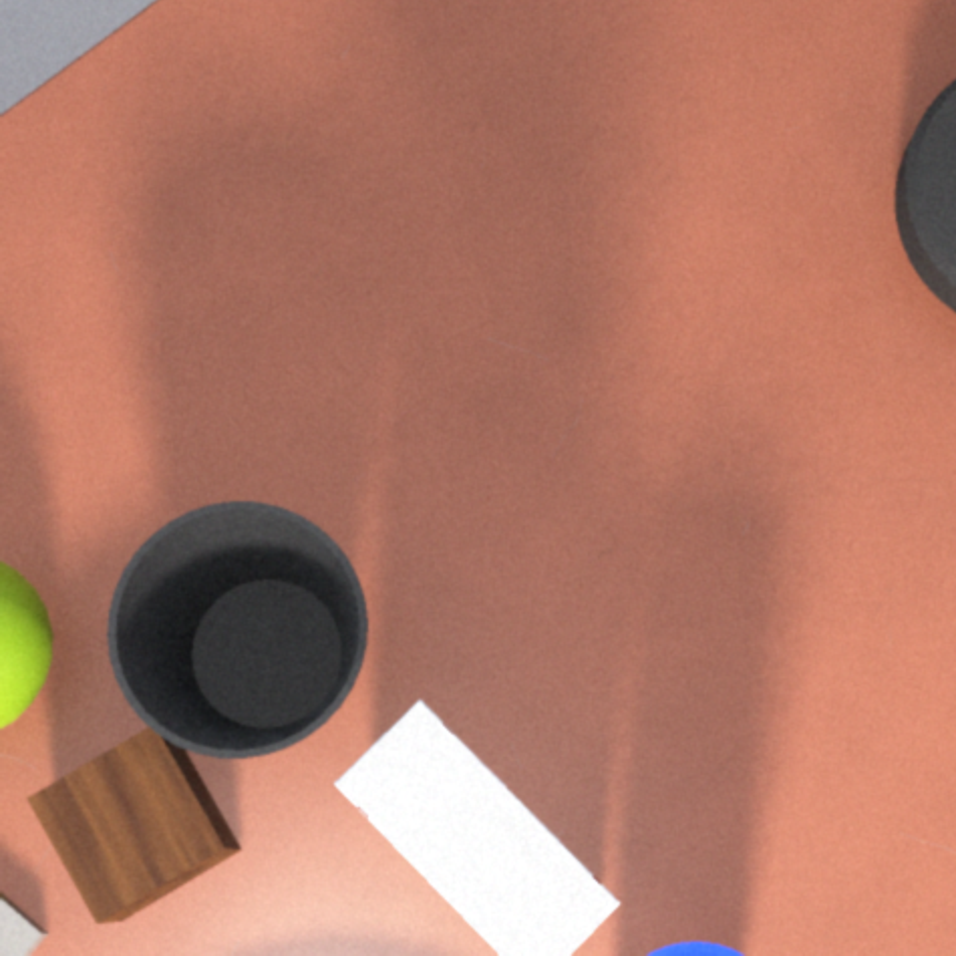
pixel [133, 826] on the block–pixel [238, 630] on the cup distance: 96 millimeters.
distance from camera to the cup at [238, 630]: 889 millimeters.
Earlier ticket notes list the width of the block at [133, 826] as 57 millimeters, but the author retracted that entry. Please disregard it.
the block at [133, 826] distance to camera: 826 millimeters.
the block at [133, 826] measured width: 58 millimeters.
